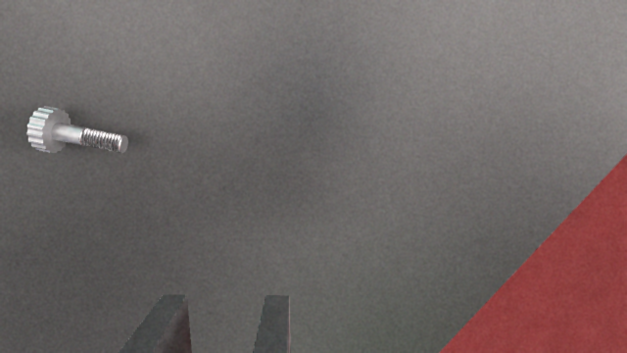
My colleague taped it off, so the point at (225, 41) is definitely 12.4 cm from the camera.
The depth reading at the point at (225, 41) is 12.4 cm.
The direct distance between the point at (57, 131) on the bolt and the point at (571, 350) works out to 60.7 cm.
